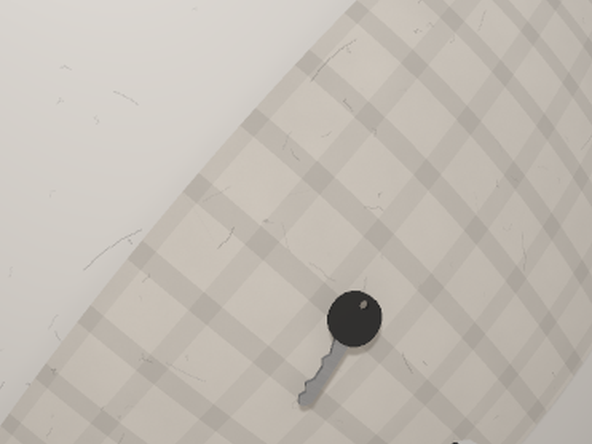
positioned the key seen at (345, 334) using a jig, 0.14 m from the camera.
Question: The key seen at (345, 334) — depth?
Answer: 0.14 m.

